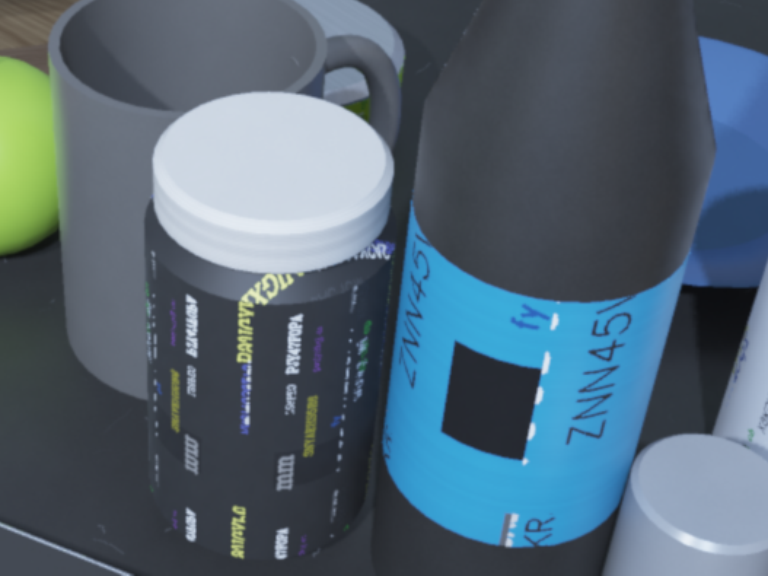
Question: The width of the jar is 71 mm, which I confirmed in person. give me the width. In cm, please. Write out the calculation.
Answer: Actual size ≈ 7.1 cm (given)
No estimate is needed, so the answer is 7.1 cm.
